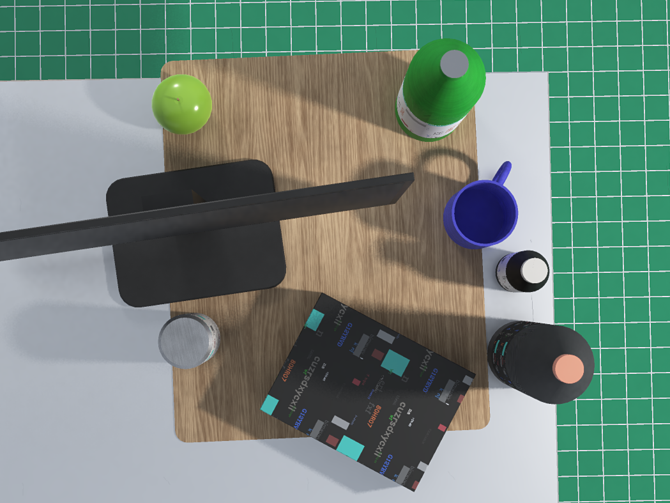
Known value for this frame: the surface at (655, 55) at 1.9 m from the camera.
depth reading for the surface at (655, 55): 1.9 m.
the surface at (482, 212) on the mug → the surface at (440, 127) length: 0.14 m.
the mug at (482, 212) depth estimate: 1.29 m.
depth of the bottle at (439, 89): 1.07 m.
